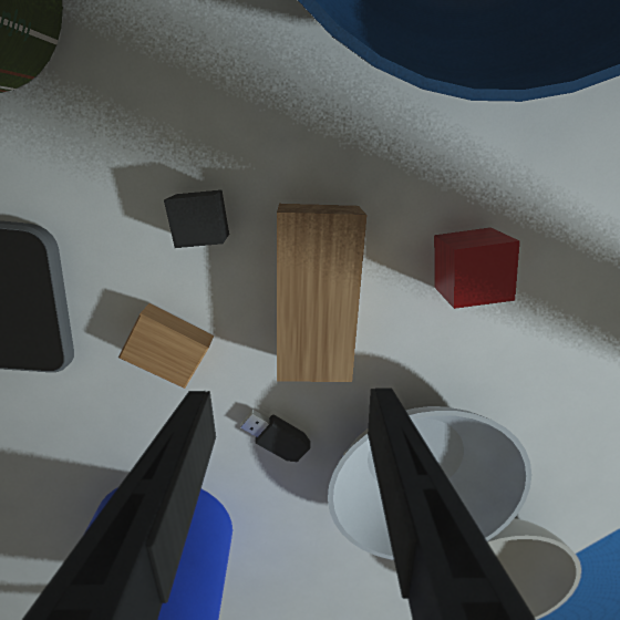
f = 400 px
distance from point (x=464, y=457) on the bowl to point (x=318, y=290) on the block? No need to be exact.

15 cm

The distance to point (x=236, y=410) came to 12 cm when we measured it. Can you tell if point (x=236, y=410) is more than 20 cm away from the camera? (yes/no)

No

